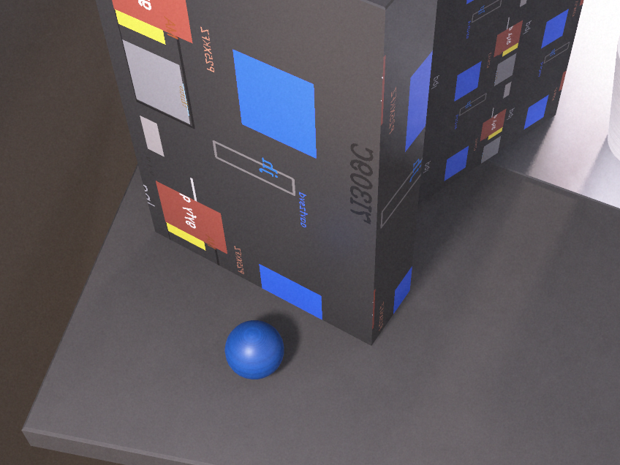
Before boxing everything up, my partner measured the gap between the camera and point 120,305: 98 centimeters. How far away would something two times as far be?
That comes to 196 centimeters.
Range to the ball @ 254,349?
That's 88.4 centimeters.
